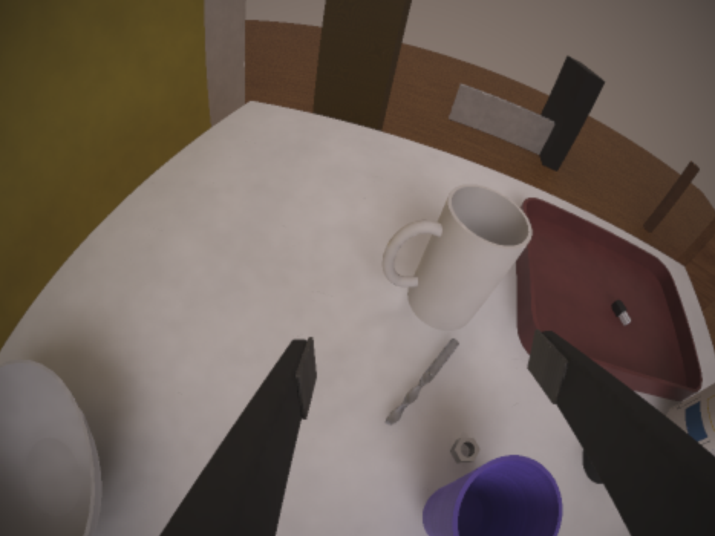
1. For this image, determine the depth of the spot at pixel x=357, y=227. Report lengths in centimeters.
Approximately 36.6 cm.
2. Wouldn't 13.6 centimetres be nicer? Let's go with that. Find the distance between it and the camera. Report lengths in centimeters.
Approximately 36.6 cm.
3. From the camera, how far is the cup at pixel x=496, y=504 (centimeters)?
Approximately 18.2 cm.
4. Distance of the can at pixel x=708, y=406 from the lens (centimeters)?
Approximately 18.6 cm.
